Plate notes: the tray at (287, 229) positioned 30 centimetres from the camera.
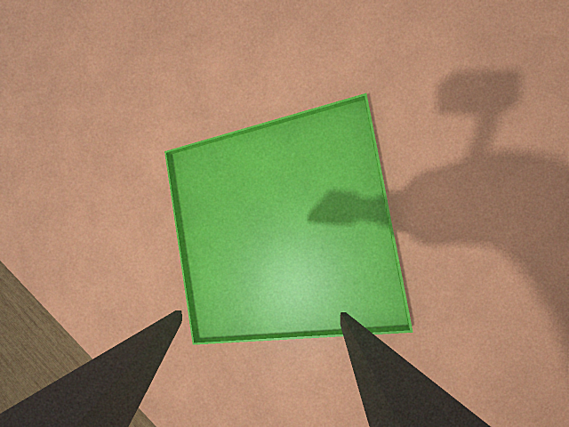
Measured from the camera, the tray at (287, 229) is 30 centimetres away.
